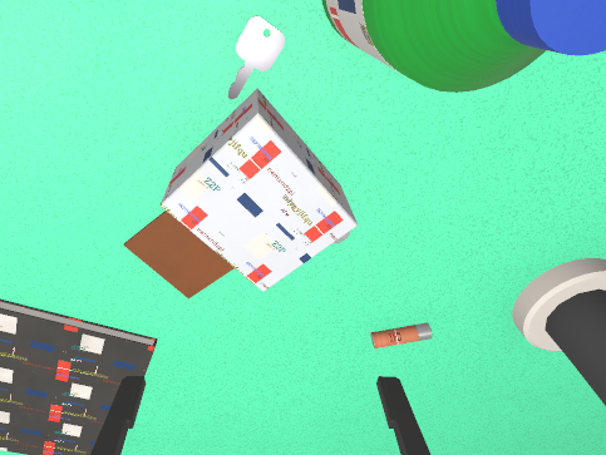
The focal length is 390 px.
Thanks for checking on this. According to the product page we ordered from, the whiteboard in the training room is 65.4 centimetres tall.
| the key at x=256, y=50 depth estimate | 22.3 centimetres. |
